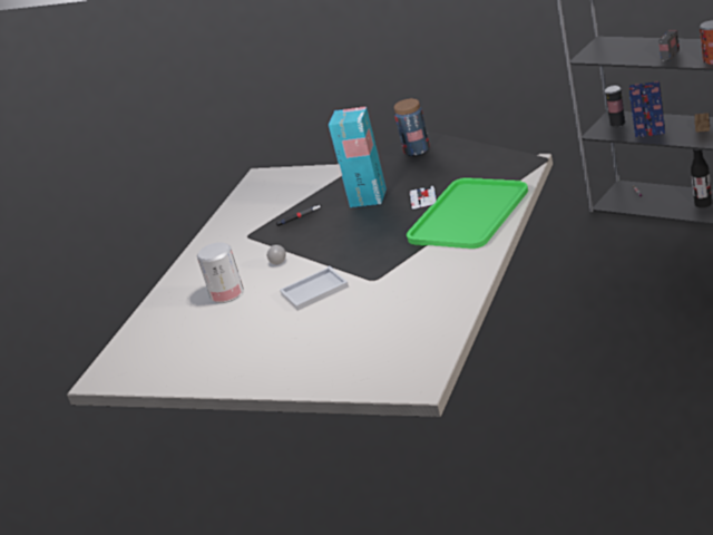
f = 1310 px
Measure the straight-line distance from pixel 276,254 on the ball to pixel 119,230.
roughly 2.67 m
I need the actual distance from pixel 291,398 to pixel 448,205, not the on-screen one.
roughly 0.7 m
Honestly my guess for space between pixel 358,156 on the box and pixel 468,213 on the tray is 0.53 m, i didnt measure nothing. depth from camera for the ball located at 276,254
roughly 2.83 m
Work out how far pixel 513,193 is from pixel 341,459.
roughly 1.17 m
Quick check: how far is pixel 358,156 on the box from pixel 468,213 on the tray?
roughly 0.29 m
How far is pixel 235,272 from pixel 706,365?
roughly 1.61 m
